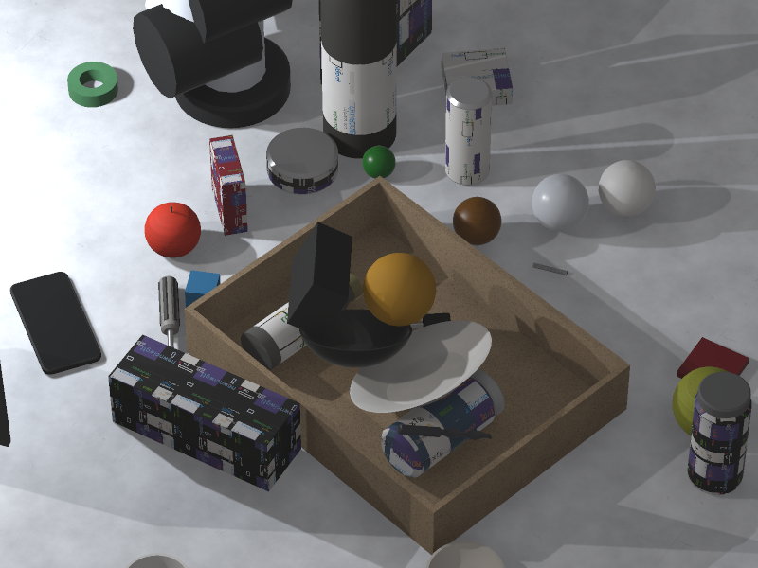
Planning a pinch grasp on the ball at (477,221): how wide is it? Just about 0.2 feet.
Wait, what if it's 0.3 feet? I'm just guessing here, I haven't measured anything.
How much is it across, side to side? I'd estimate 0.2 feet.
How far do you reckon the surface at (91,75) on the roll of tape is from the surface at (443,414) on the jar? The distance is about 2.4 feet.
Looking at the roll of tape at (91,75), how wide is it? About 0.2 feet across.
